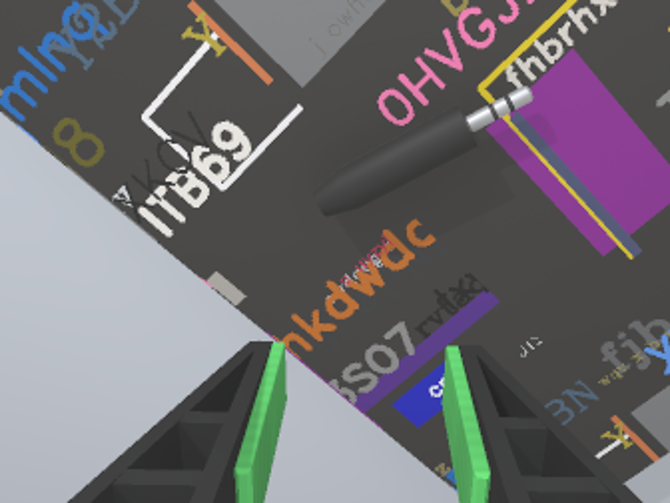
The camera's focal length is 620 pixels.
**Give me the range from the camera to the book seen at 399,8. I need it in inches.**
around 4.8 in

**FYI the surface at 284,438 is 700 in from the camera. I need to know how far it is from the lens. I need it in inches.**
About 6.9 in, going by the photo. Is 700 in a typo?

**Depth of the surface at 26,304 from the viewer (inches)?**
around 6.5 in

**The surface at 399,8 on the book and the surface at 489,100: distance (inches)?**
around 1 in

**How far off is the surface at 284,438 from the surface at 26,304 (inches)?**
around 3 in

